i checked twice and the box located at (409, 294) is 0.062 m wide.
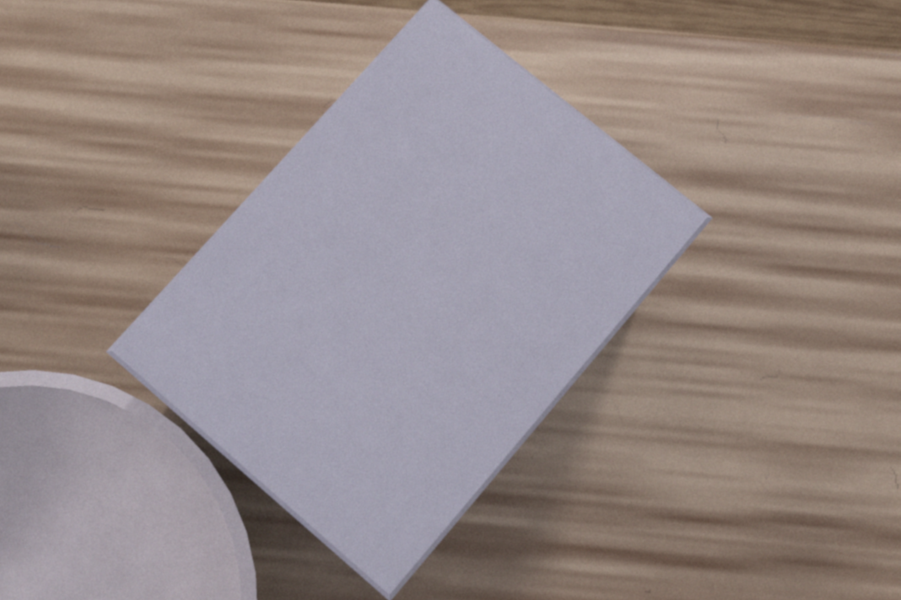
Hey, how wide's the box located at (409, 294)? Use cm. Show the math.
True span ≈ 6.2 cm (as stated)
There's nothing to calculate: the width is 6.2 cm.
